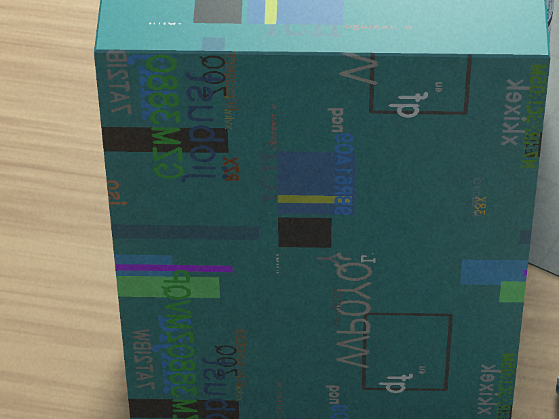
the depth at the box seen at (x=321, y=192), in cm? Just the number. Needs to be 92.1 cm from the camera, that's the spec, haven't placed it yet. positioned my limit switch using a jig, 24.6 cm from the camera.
81
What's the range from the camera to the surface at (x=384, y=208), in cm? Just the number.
81.6
